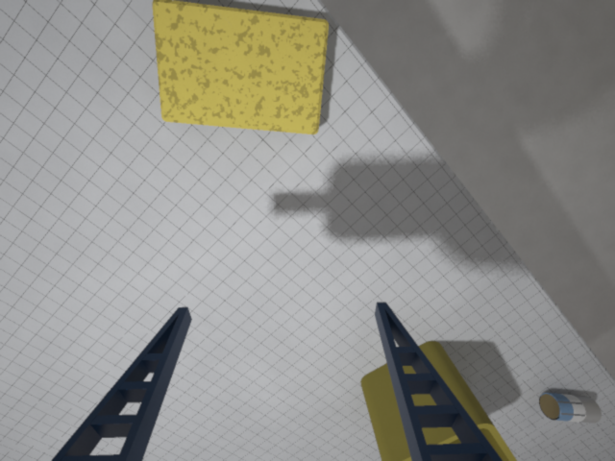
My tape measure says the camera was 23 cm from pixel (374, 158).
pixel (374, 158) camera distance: 23 cm
